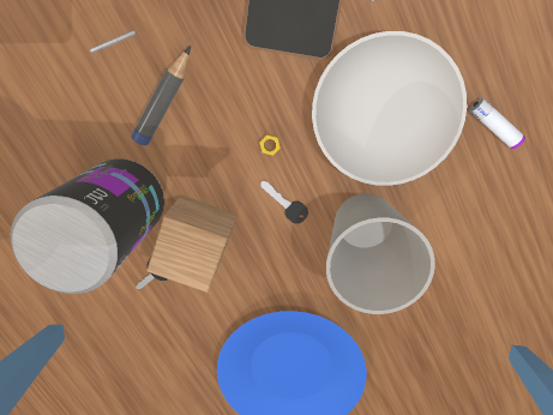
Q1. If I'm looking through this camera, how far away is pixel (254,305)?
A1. 431 millimeters

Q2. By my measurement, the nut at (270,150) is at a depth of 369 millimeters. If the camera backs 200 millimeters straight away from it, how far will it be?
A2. 569 millimeters

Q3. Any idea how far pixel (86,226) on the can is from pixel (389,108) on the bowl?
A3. 248 millimeters

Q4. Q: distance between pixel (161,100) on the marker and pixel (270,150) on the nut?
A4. 99 millimeters

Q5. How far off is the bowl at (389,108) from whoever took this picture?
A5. 350 millimeters

